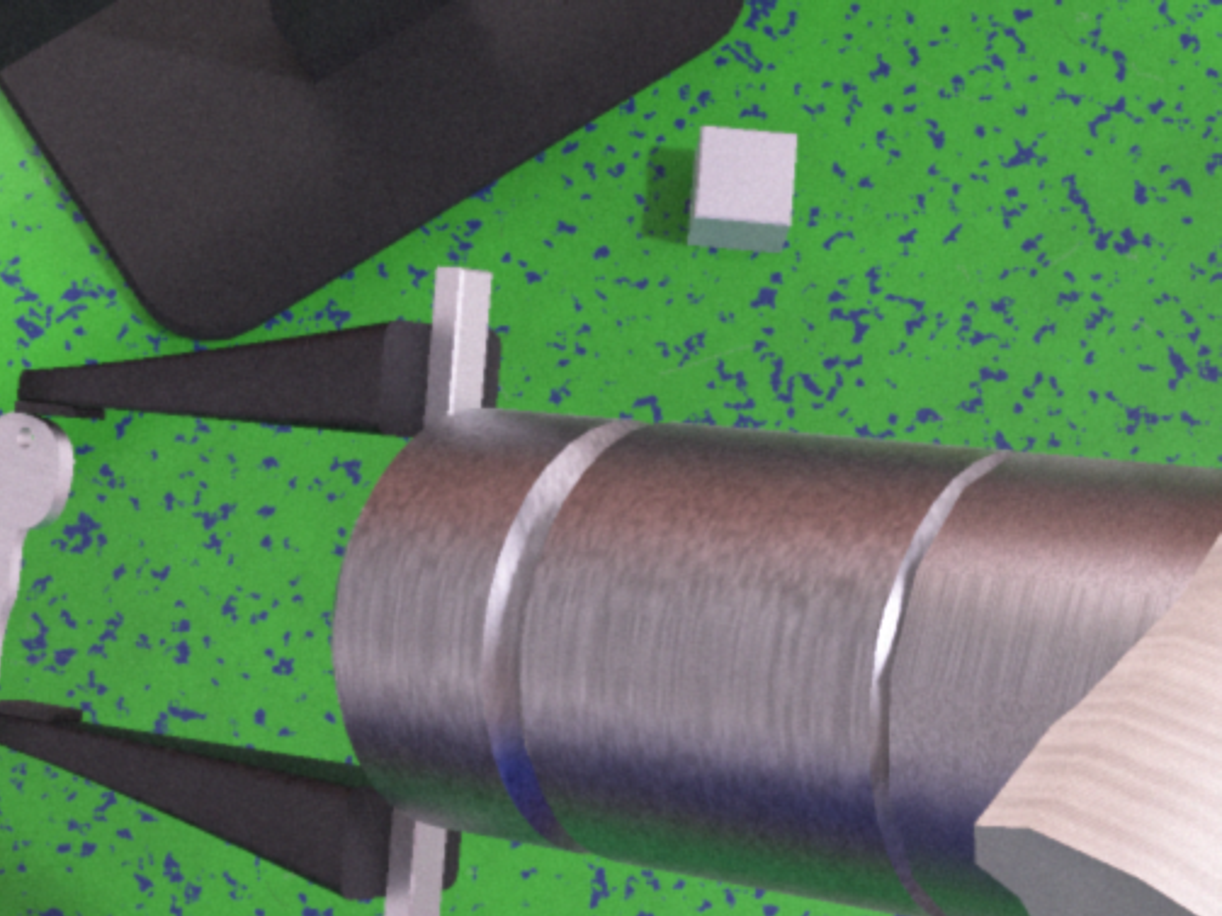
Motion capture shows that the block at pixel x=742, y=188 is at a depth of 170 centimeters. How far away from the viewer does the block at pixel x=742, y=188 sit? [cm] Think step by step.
Depth ≈ 170.0 cm (your figure)
No estimate is needed, so the answer is 170.0 cm.
